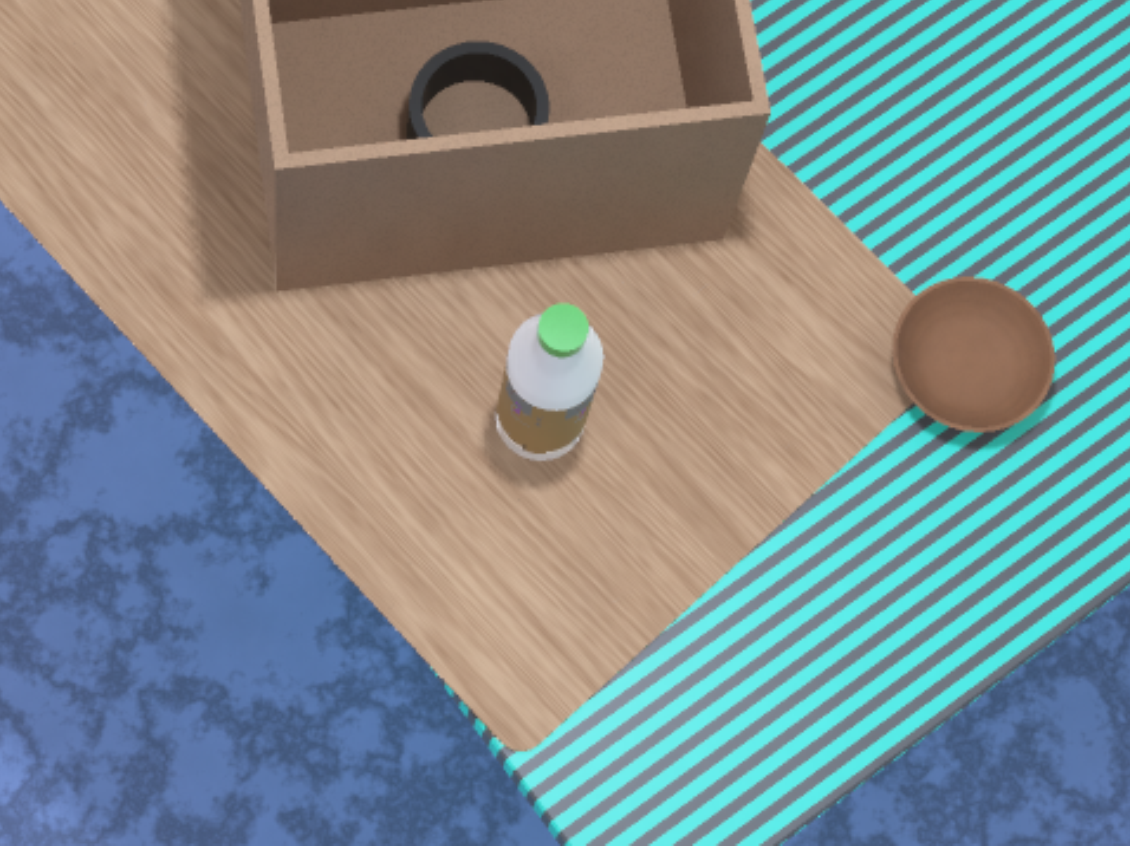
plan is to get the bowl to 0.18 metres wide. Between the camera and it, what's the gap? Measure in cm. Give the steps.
True size ≈ 10.7 cm
Endpoints: (916, 296), (1033, 413)
Size in pixels = √((1033 - 916)² + (413 - 296)²) = 165 px
Focal length ≈ 3120 px
Distance from the camera = focal length · true size / size in pixels = 3120 · 10.7 / 165 = 202.3 cm
